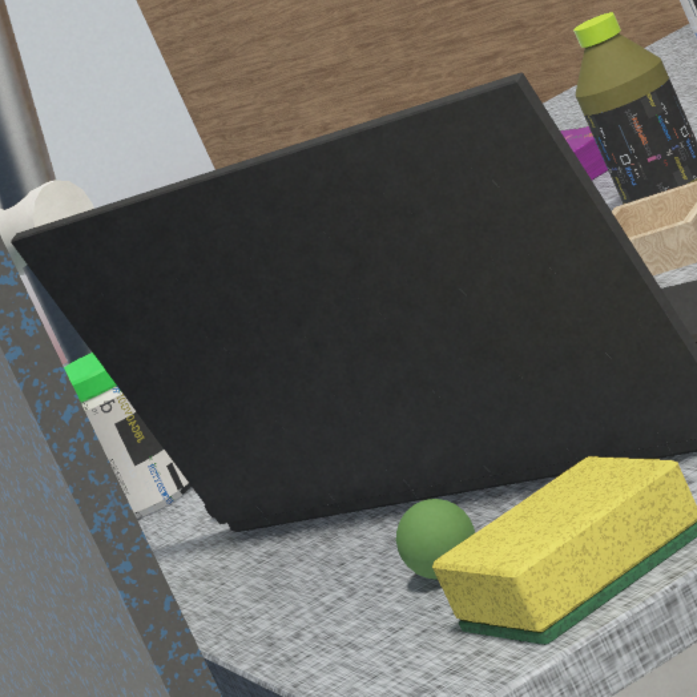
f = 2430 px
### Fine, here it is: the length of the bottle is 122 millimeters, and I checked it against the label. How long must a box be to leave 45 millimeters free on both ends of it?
212 millimeters

